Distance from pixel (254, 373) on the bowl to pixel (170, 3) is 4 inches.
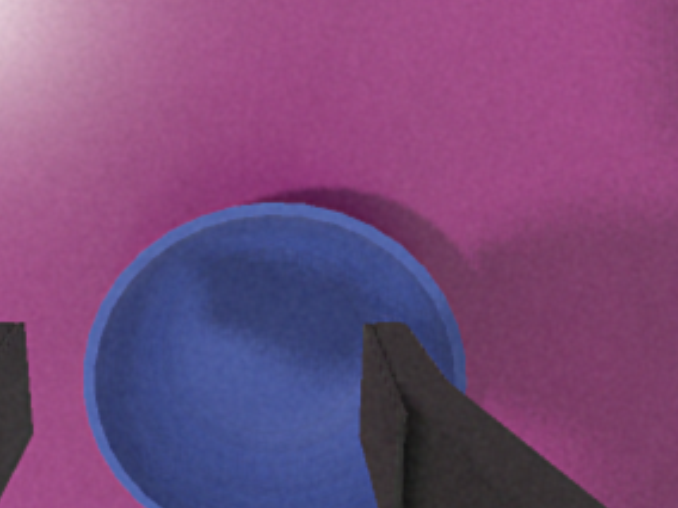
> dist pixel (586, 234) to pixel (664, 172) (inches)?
1 inch
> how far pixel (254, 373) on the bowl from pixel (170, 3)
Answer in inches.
4 inches
